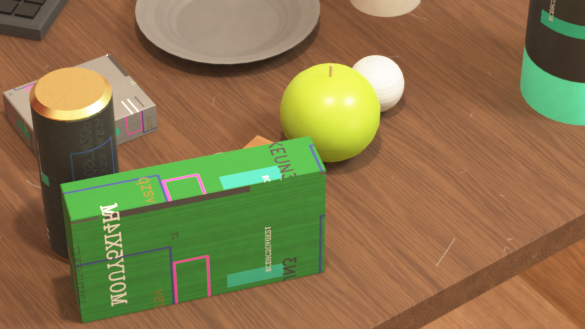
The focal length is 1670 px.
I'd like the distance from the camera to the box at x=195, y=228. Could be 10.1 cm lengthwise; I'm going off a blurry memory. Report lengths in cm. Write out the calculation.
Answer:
True size ~ 16.9 cm
Edges: (68, 254), (325, 204)
Size in pixels = sqrt((325 - 68)**2 + (254 - 204)**2) = 262 px
Depth = focal length * true size / size in pixels = 1670 * 16.9 / 262 = 107.7 cm
